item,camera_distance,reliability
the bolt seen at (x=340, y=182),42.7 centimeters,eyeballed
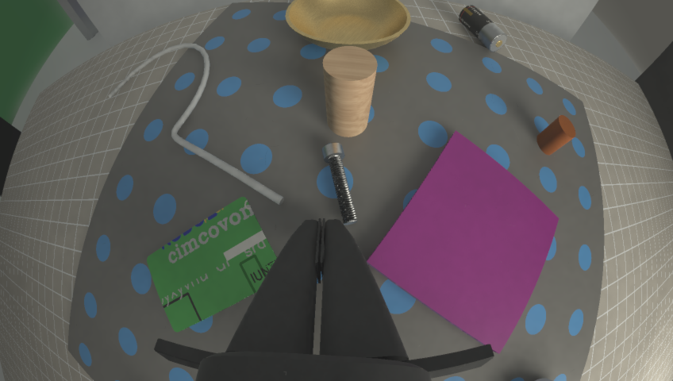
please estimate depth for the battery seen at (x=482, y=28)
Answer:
I'd estimate 17.6 centimeters.
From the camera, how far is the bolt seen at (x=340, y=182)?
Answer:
13.6 centimeters.
